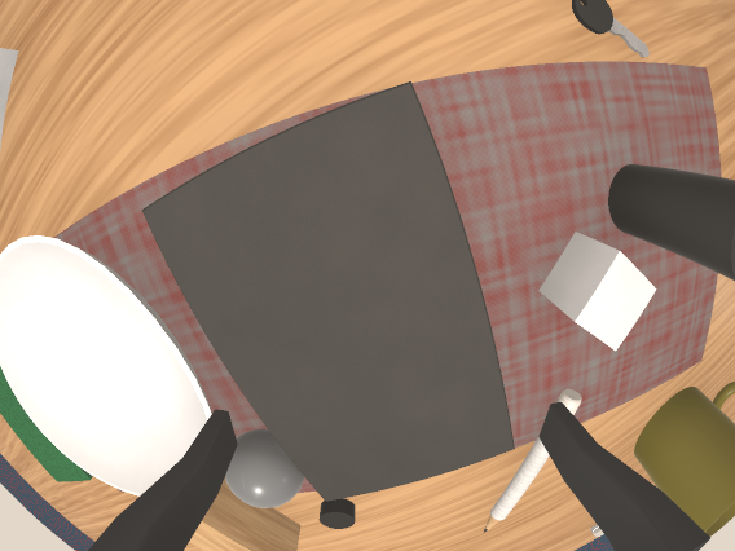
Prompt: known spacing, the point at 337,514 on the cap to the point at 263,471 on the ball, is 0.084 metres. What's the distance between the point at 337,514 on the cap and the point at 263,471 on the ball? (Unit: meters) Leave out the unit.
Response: 0.084

